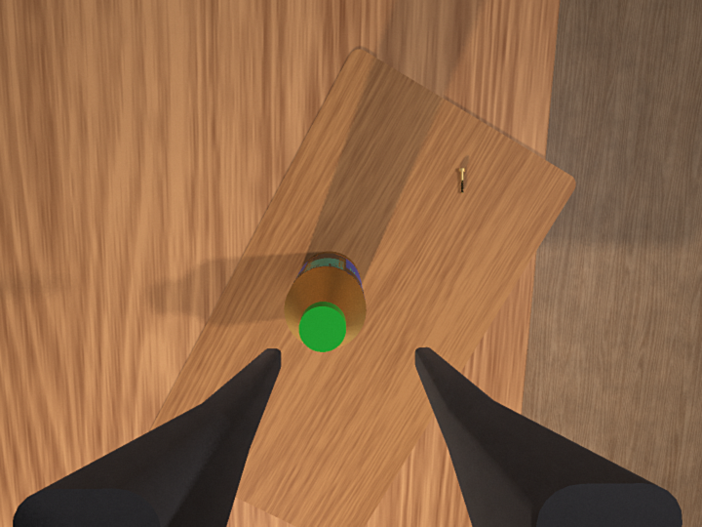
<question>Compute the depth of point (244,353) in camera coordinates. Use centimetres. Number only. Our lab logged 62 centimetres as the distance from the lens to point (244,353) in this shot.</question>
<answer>62</answer>
